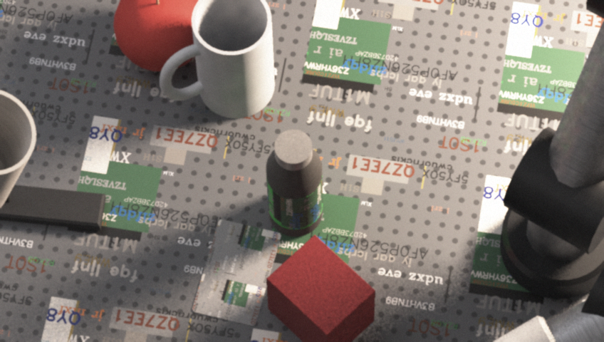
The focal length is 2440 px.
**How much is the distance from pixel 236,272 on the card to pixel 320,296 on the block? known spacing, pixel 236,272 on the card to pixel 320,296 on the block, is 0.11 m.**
0.11 m

